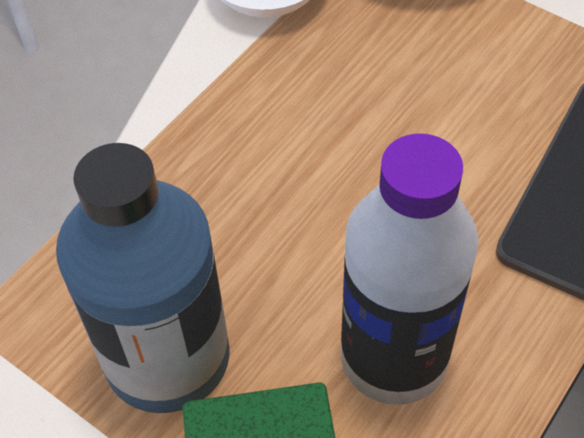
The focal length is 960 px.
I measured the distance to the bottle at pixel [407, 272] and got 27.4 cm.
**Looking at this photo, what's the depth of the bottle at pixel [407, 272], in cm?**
27.4 cm

